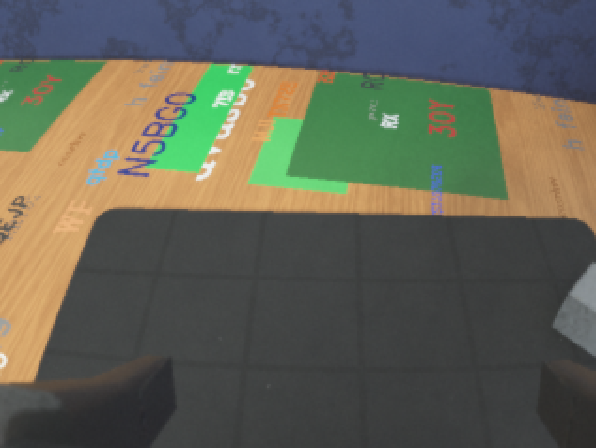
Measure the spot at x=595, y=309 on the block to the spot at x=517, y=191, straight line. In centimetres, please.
12 centimetres.
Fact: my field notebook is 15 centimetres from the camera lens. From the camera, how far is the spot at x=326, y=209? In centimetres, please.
31.6 centimetres.
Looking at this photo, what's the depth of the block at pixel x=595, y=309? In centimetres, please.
22.1 centimetres.
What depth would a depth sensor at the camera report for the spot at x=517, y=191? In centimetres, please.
32.5 centimetres.
